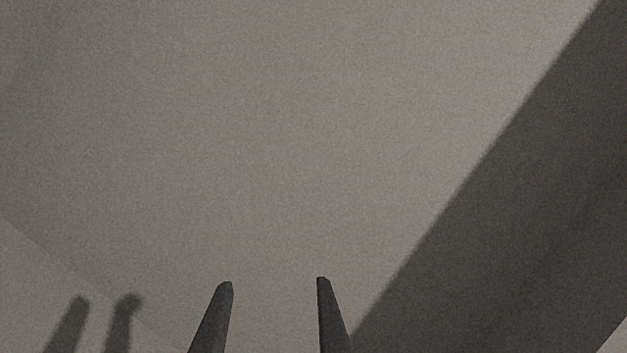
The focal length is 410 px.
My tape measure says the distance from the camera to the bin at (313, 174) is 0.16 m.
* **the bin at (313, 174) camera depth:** 0.16 m
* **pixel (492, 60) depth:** 0.15 m
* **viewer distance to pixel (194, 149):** 0.17 m
